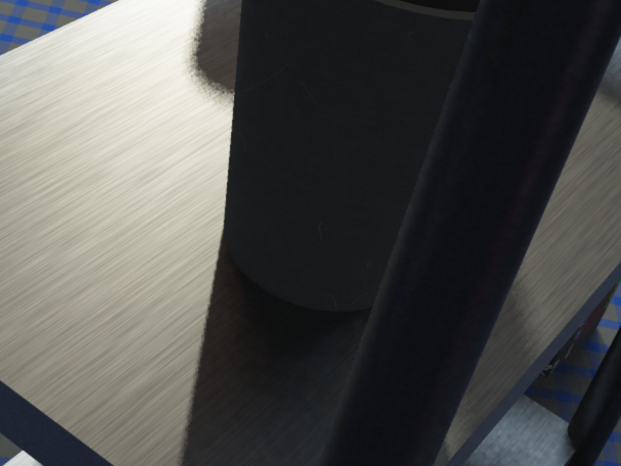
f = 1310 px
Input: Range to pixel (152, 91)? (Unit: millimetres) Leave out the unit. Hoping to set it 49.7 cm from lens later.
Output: 381
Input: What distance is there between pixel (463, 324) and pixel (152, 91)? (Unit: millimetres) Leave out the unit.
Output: 205
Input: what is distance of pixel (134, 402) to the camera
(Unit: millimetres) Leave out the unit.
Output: 293
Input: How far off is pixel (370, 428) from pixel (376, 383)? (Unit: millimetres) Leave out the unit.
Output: 10
